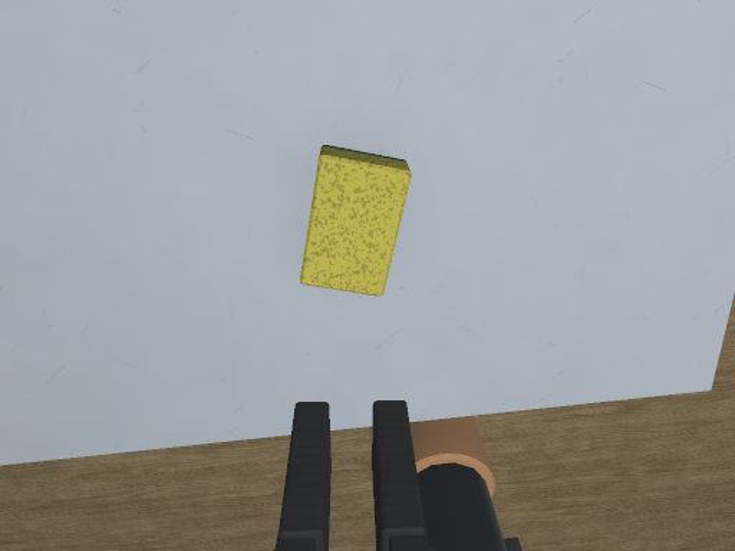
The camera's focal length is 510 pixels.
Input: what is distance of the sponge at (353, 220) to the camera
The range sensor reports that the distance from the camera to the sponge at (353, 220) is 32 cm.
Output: 32 cm from the camera.
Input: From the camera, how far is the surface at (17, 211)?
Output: The depth is 34.4 cm.
